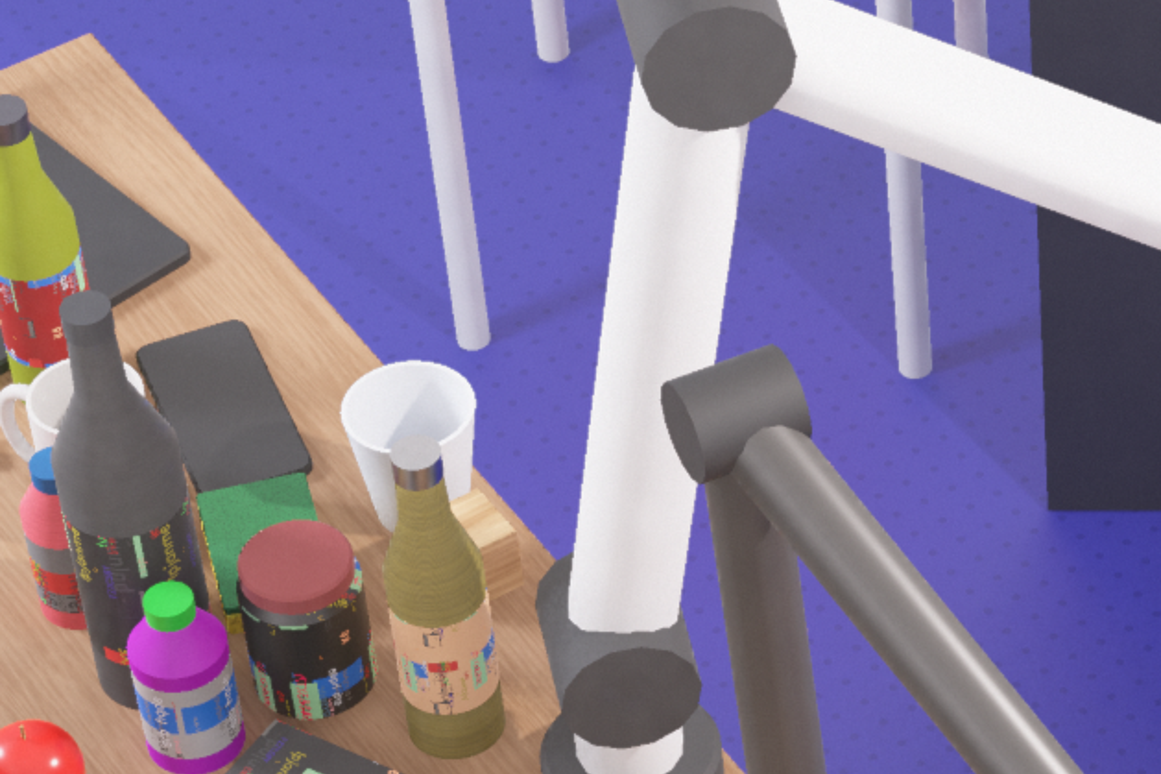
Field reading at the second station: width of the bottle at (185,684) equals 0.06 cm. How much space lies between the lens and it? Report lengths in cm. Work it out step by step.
0.06 cm can't be right, so I'll go by the picture.
Physical size ≈ 5.8 cm
Edge pixels: (136, 687), (232, 668)
Size in pixels = √((232 - 136)² + (687 - 668)²) = 98 px
Focal length ≈ 5540 px
Depth = focal length × physical size / size in pixels = 5540 × 5.8 / 98 = 327.9 cm
